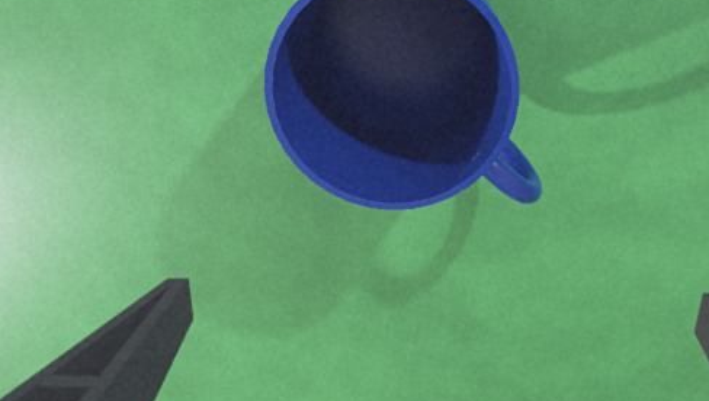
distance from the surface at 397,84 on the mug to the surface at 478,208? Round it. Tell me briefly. ~8 cm
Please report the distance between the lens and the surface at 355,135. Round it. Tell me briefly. Maybe 31 cm.
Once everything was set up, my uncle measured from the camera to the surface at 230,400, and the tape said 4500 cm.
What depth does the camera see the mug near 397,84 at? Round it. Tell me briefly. About 32 cm from the camera.
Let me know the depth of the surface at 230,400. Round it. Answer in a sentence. Roughly 41 cm. The 4500 cm figure must have the wrong number or unit.
